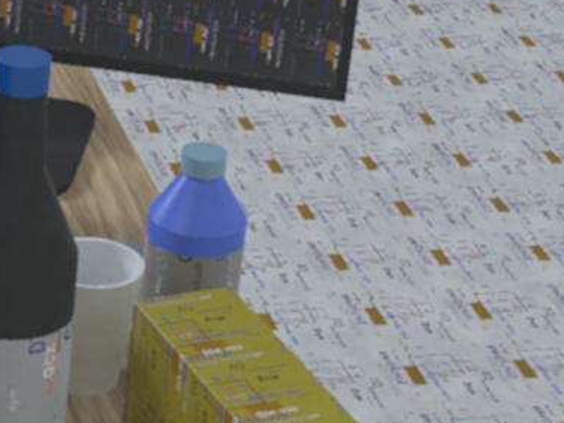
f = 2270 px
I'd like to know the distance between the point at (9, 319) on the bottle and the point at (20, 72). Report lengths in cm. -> 13.7
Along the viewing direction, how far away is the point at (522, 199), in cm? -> 373.9
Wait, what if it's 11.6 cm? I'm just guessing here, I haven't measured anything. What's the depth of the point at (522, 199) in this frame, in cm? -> 373.9
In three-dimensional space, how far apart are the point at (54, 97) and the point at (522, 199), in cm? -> 197.3
